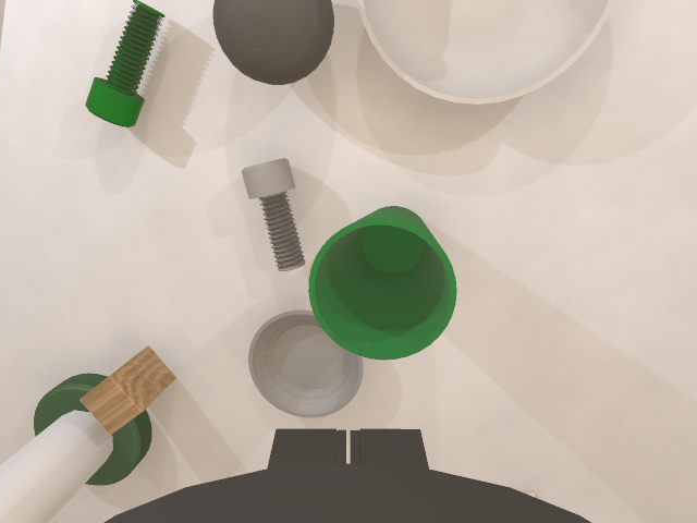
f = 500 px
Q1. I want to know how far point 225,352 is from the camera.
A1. 14.8 in

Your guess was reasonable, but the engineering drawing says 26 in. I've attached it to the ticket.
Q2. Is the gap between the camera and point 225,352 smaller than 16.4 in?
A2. no

